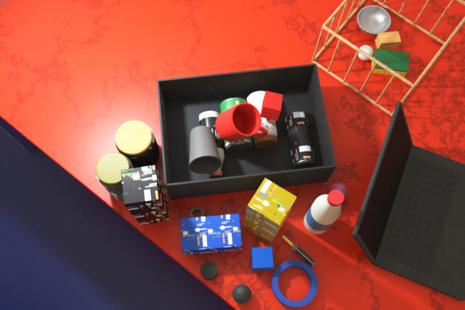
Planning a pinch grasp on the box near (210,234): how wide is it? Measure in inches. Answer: 3.2 in
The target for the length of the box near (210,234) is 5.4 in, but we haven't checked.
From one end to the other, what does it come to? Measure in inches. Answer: 5.1 in
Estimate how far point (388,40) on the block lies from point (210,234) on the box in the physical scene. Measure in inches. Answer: 27.2 in
